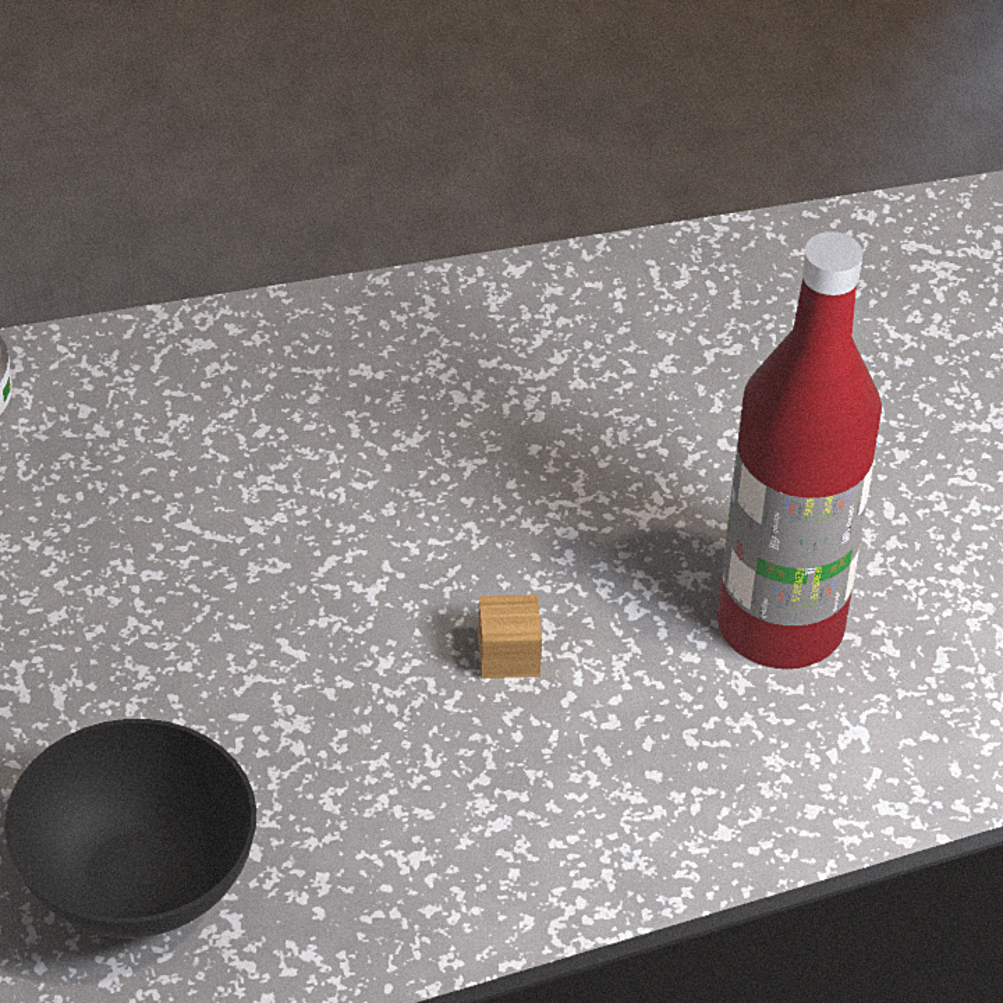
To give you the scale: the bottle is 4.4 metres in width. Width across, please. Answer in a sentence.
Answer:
That 4.4 metres doesn't fit this picture. I'd estimate 0.07 metres.
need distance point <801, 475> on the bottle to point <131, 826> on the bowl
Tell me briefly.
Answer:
0.42 metres or so.
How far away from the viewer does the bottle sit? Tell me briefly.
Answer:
Somewhere near 1.8 metres.
